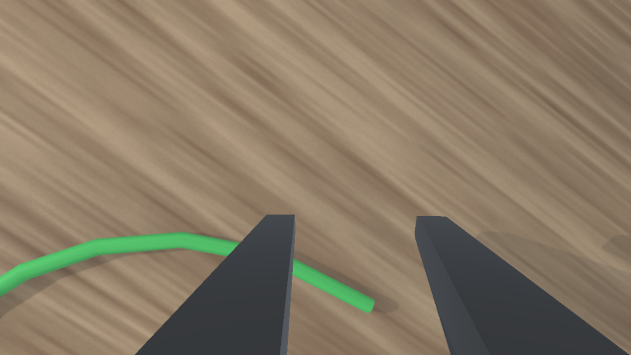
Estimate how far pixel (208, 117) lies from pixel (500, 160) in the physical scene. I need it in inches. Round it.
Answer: 4
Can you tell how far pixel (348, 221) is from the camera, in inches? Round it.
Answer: 5
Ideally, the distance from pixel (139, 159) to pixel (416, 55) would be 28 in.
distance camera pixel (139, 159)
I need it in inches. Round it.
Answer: 5
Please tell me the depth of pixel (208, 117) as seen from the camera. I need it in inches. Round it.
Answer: 5
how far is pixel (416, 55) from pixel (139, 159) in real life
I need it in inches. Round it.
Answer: 4
